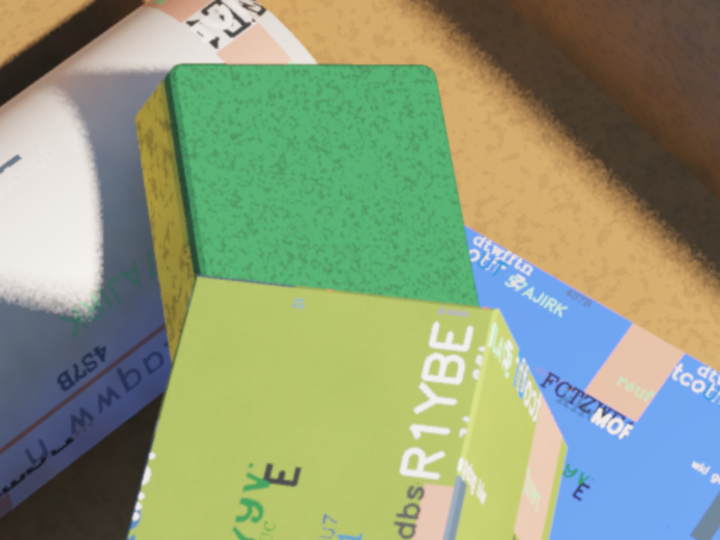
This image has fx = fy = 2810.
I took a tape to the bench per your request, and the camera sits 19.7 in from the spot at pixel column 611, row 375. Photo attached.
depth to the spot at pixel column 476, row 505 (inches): 14.8
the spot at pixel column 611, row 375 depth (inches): 19.7
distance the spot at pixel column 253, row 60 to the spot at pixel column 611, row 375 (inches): 3.4
